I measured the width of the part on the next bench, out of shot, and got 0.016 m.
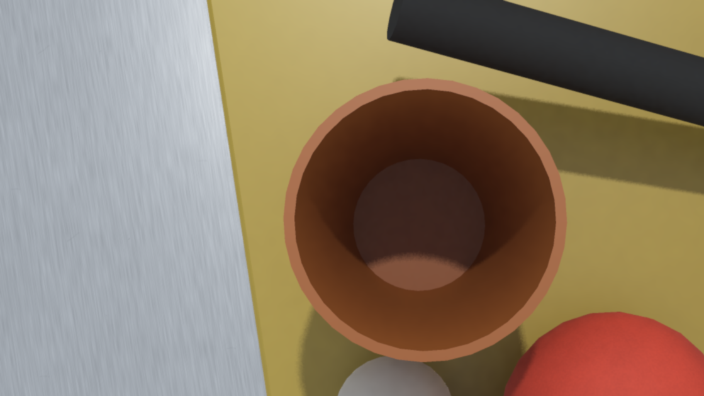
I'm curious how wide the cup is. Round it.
0.08 m
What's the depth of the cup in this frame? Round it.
0.43 m
